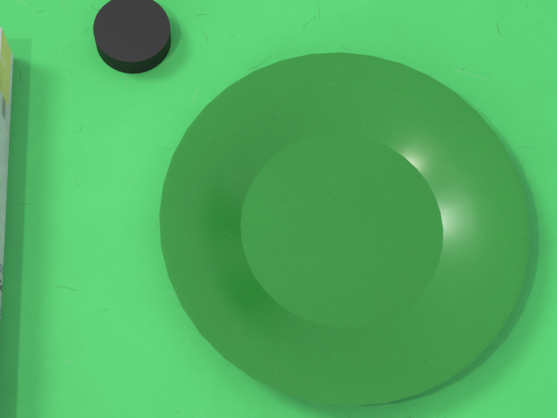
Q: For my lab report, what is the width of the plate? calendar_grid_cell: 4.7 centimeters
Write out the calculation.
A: Distance ~ 44.2 cm
Endpoints: (159, 209), (529, 248)
Size in pixels = sqrt((529 - 159)**2 + (248 - 209)**2) = 372 px
Focal length ~ 980 px
Physical size = distance * size in pixels / focal length = 44.2 * 372 / 980 = 16.8 cm
